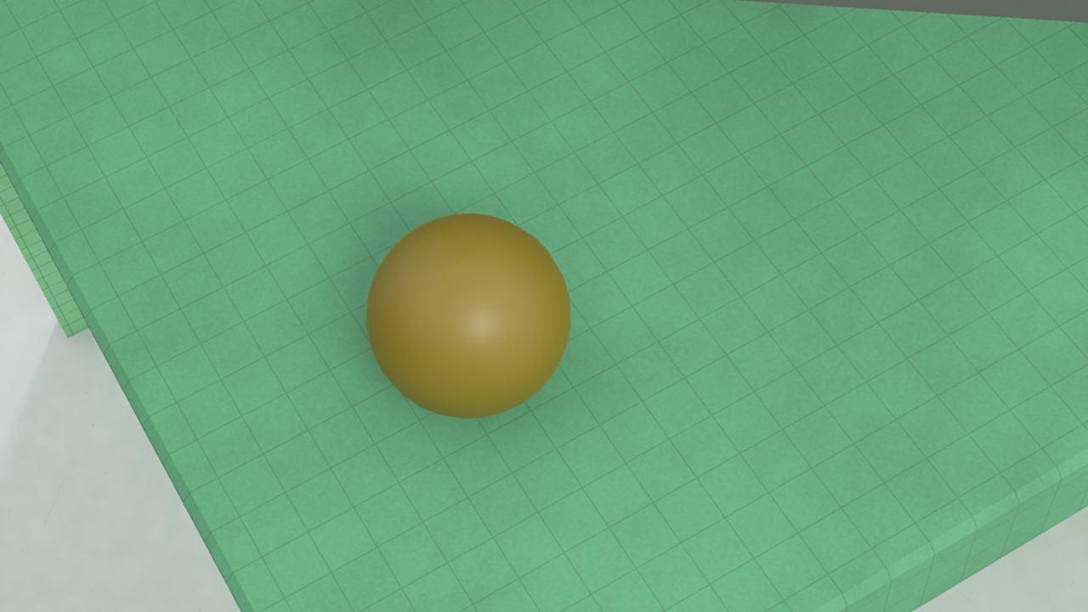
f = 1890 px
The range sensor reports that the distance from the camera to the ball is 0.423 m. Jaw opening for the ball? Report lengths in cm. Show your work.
Depth = 42.3 cm (your figure)
Endpoints: (365, 316), (570, 316)
Apparent size = 570 - 365 = 205 px
Real size = depth * apparent size / focal length = 42.3 * 205 / 1890 = 4.6 cm
